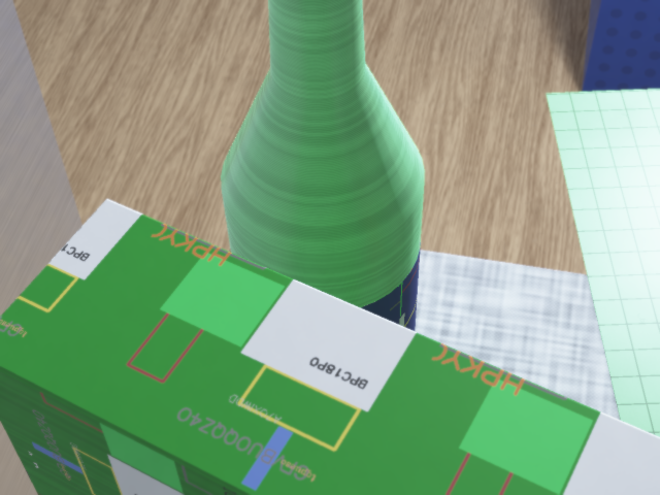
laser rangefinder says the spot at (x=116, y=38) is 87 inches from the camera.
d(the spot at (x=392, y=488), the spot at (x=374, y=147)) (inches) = 7
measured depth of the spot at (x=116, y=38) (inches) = 87
